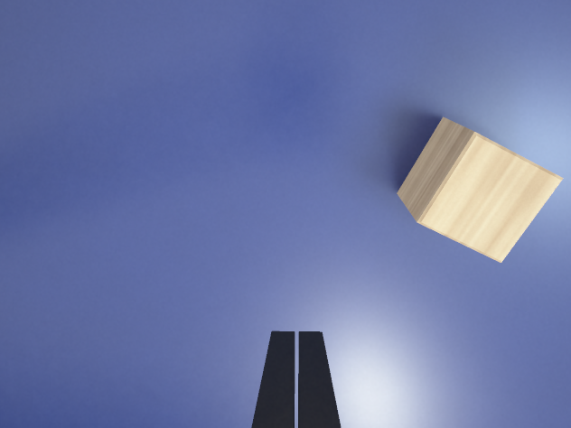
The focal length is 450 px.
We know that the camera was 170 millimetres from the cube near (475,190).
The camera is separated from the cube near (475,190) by 170 millimetres.
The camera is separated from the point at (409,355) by 245 millimetres.
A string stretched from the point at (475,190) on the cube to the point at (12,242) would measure 219 millimetres.
